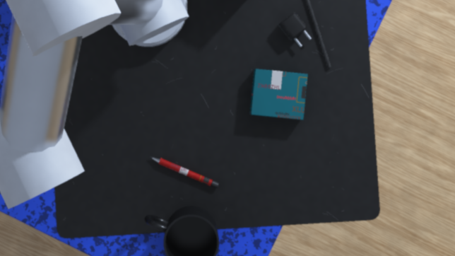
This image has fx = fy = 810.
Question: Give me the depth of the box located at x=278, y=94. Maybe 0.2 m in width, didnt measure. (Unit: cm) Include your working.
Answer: Physical size ≈ 8.5 cm
Edge pixels: (251, 91), (305, 96)
Apparent size = sqrt((305 - 251)^2 + (96 - 91)^2) = 54 px
Distance from the camera = focal length * physical size / apparent size = 810 * 8.5 / 54 = 127.5 cm
